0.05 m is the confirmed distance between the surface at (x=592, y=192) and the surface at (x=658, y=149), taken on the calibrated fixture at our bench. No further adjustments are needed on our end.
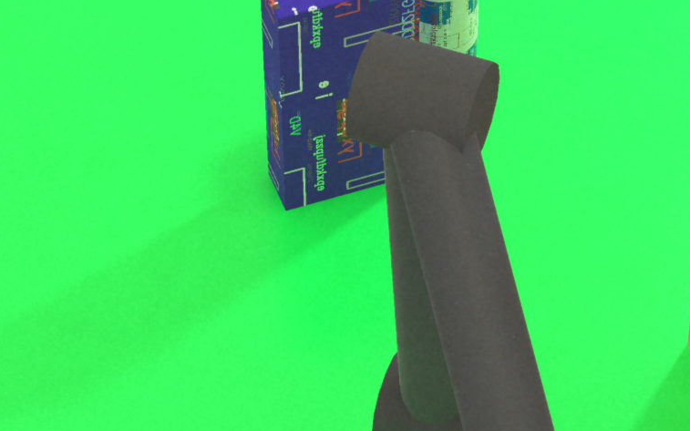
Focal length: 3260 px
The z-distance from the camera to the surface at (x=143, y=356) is 1.73 m.
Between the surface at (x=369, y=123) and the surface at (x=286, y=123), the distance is 0.36 m.
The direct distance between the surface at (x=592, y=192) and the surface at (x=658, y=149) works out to 0.05 m.
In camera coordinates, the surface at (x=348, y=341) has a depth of 1.74 m.
